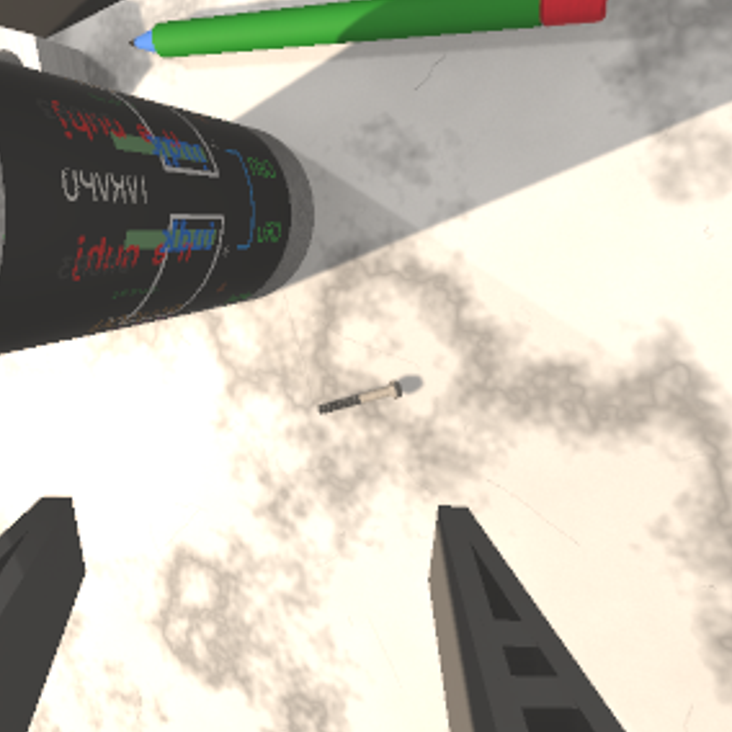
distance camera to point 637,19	14 cm
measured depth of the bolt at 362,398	18 cm
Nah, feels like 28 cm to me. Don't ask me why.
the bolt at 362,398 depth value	18 cm
